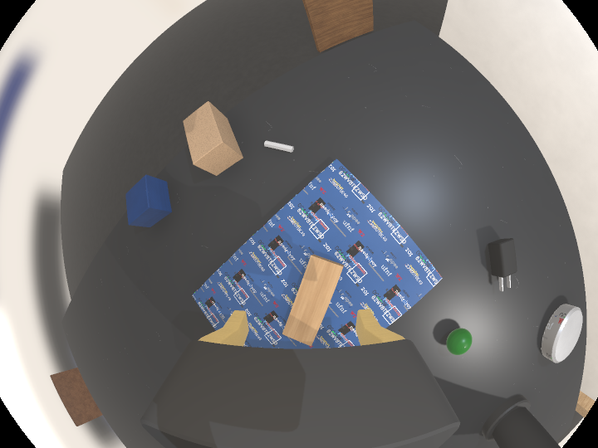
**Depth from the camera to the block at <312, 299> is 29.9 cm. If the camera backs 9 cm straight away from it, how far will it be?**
38.9 cm

